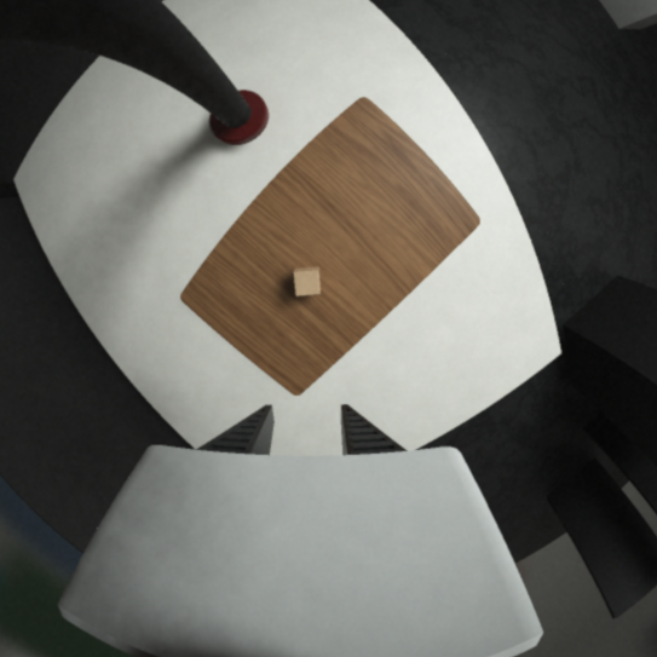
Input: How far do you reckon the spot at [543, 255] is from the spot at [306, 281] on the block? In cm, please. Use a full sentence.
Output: Going straight from the spot at [306, 281] on the block to the spot at [543, 255] covers 125 centimeters.
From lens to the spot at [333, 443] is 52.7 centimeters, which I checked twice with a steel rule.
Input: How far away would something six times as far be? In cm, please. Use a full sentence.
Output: It works out to 316.2 centimeters.
